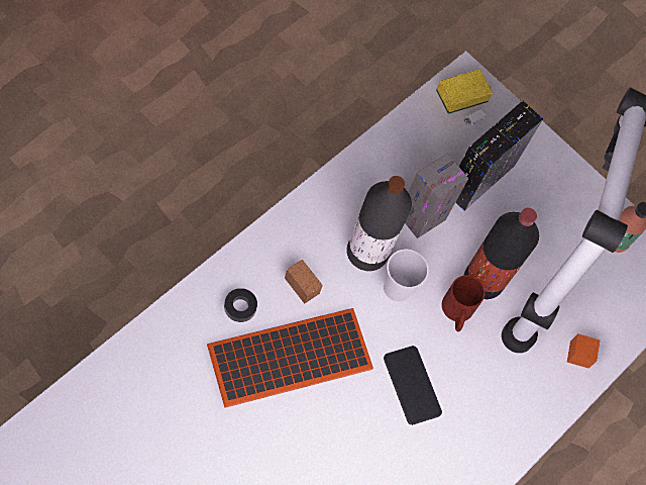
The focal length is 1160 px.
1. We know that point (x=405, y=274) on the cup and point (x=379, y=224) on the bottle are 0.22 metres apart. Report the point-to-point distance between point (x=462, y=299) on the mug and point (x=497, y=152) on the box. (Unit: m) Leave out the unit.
0.31
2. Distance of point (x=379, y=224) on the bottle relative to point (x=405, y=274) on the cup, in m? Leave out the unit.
0.22
